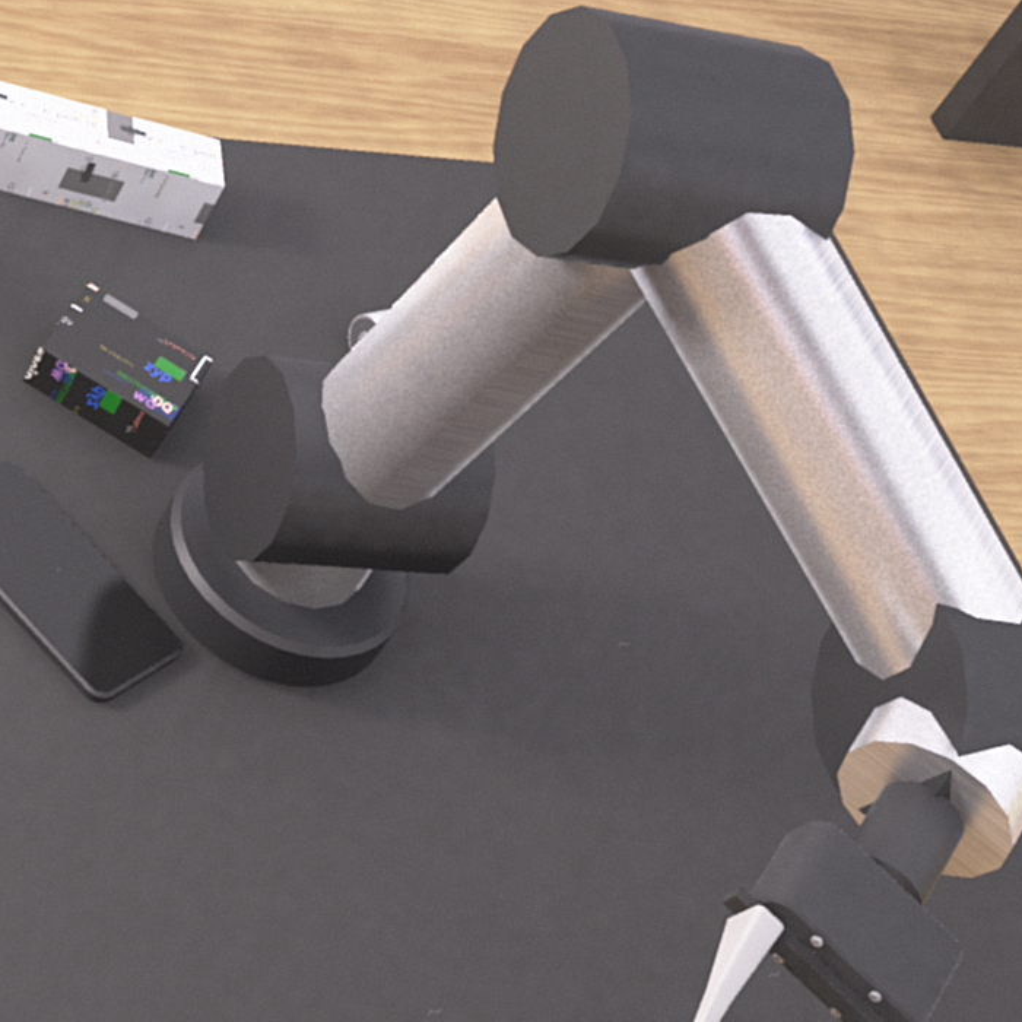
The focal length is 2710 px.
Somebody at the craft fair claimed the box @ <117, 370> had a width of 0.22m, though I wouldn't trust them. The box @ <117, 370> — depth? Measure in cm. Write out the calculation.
True size ≈ 8.4 cm
Endpoints: (52, 330), (182, 409)
Size in pixels = √((182 − 52)² + (409 − 330)²) = 152 px
Depth = focal length × true size ÷ size in pixels = 2710 × 8.4 ÷ 152 = 149.8 cm
